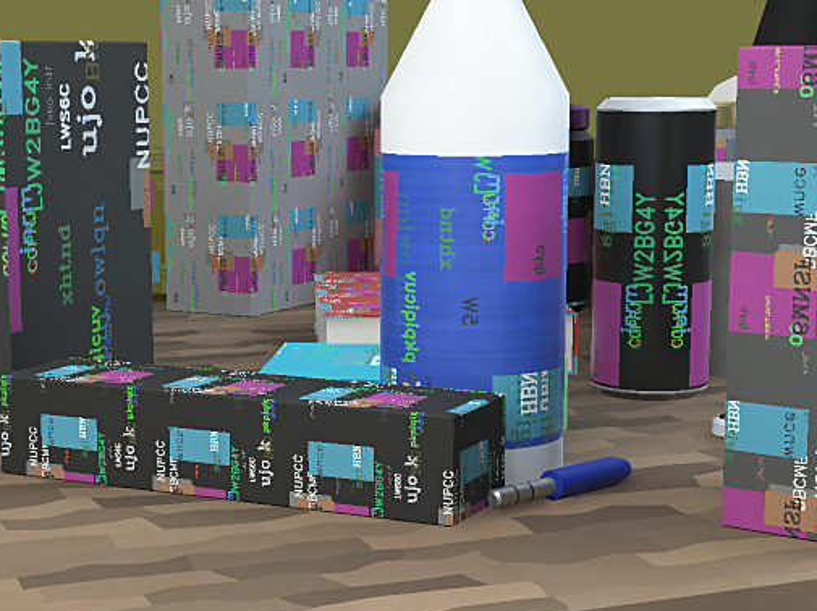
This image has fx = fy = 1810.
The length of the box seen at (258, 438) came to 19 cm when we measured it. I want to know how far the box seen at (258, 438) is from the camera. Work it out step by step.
Actual span ~ 19.0 cm (your figure)
Edges: (0, 420), (503, 462)
Span in pixels = sqrt((503 - 0)**2 + (462 - 420)**2) = 505 px
Depth = focal length * actual span / span in pixels = 1810 * 19.0 / 505 = 68.1 cm
